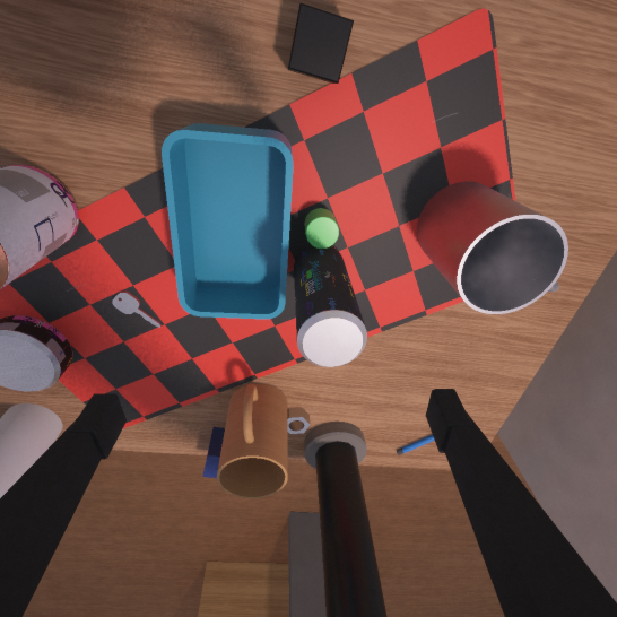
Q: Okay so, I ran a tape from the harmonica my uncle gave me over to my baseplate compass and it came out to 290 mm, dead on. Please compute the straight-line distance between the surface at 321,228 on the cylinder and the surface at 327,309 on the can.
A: 103 mm
